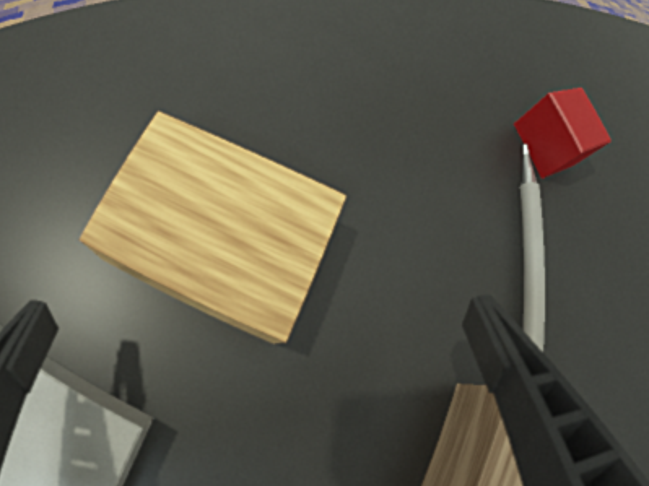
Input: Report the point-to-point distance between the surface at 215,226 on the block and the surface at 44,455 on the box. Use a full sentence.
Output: The segment joining the surface at 215,226 on the block and the surface at 44,455 on the box has a length of 9.3 cm.
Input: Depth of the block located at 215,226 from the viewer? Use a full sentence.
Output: Seen from the camera, the block located at 215,226 lies at a depth of 12.1 cm.
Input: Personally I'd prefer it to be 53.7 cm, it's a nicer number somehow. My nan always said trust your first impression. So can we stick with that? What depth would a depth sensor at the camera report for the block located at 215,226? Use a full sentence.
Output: The scene depth at the block located at 215,226 is 12.1 cm.
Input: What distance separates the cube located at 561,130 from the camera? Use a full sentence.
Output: The camera sees the cube located at 561,130 at a depth of 17.4 cm.
